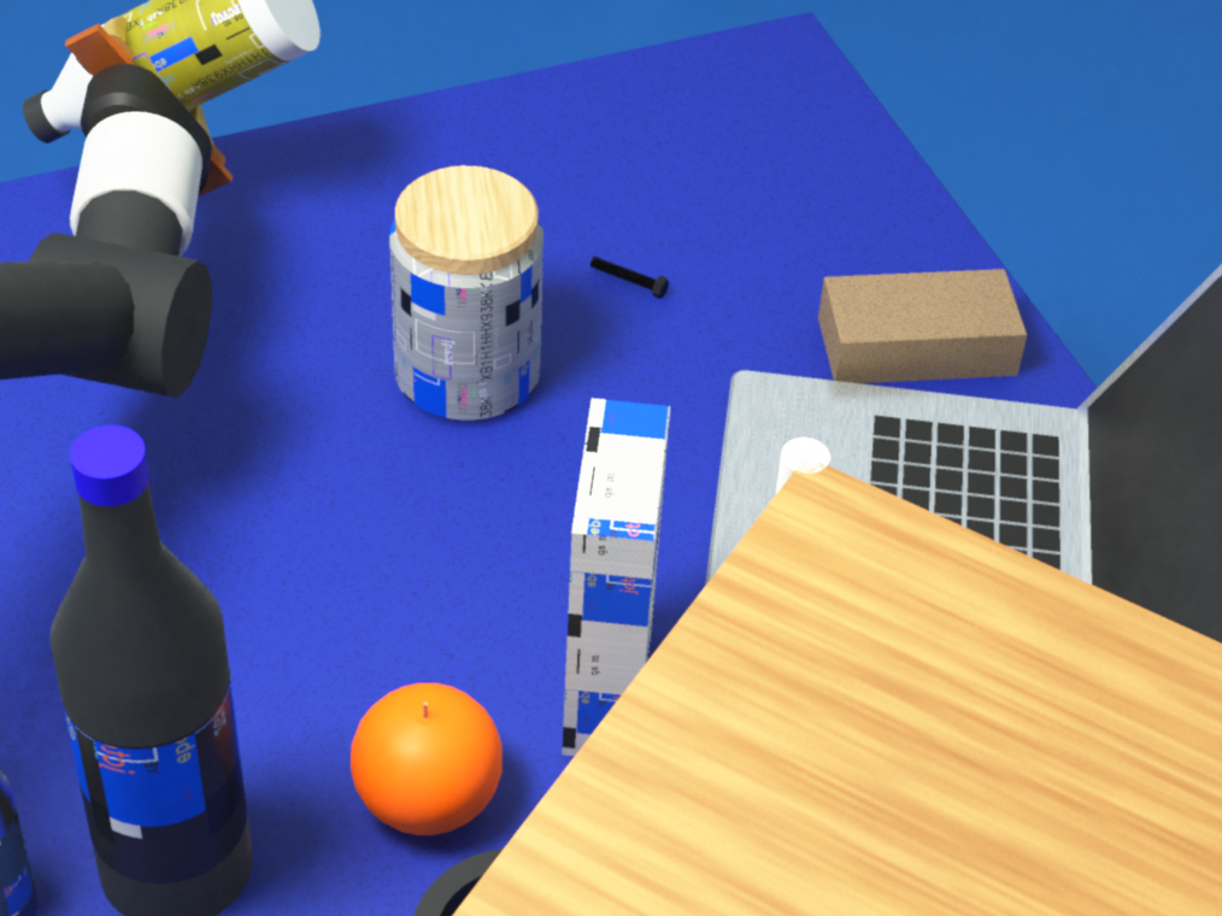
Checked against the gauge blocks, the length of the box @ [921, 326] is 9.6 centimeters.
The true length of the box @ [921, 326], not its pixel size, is 9.6 centimeters.
